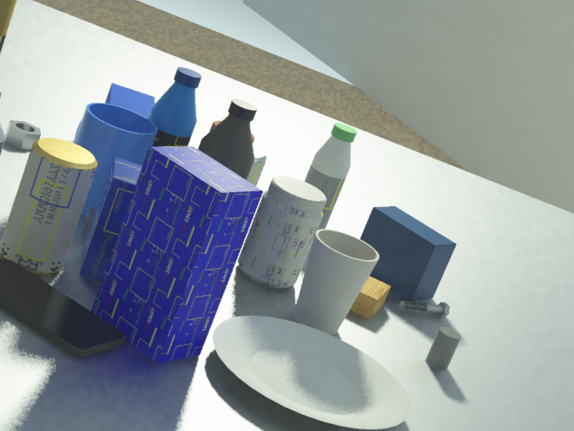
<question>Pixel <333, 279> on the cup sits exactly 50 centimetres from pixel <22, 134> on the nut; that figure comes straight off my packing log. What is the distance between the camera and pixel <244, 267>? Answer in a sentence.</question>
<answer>The z-distance from the camera to pixel <244, 267> is 178 centimetres.</answer>
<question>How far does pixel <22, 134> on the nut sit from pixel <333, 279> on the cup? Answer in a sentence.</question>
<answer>In the real scene, pixel <333, 279> on the cup and pixel <22, 134> on the nut are separated by 50 centimetres, point to point.</answer>
